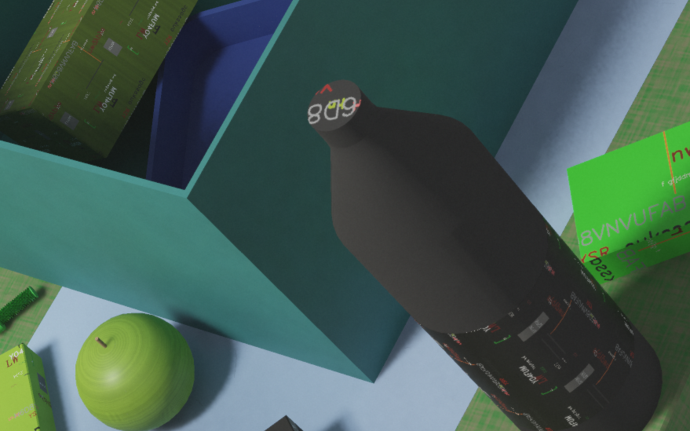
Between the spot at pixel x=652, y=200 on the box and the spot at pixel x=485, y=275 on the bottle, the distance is 0.2 meters.
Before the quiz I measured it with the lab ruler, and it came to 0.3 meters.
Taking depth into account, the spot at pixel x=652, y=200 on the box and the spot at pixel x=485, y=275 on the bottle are 0.3 meters apart.
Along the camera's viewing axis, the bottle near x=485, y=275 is 2 meters out.
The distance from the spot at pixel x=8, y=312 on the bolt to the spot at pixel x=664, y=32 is 0.7 meters.
